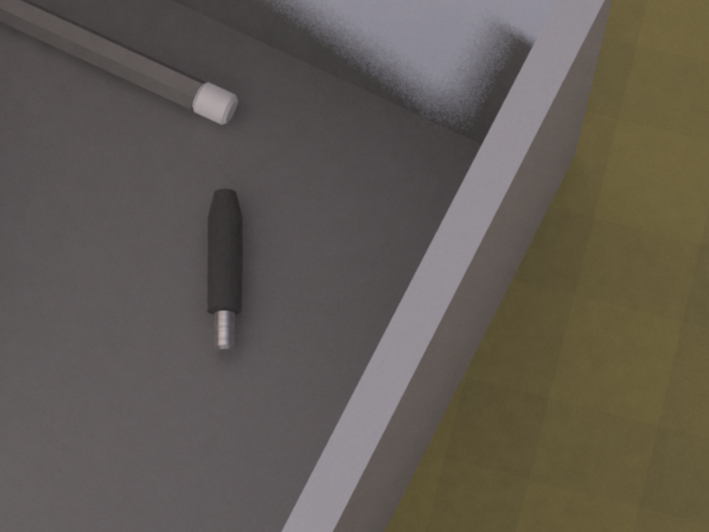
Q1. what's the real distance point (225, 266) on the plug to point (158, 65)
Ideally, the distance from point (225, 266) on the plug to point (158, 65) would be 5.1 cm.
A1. Around 6.1 cm.

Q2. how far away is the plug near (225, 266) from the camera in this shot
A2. Around 68.8 cm.

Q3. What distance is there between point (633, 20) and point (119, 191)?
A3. Around 15 cm.

